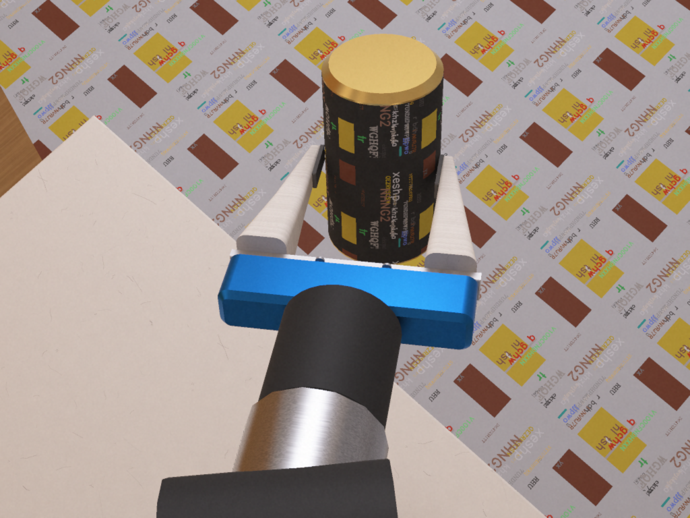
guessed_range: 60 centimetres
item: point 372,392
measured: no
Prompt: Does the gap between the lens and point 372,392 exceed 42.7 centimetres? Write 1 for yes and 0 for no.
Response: 1

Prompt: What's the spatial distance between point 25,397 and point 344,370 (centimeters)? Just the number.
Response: 46.5

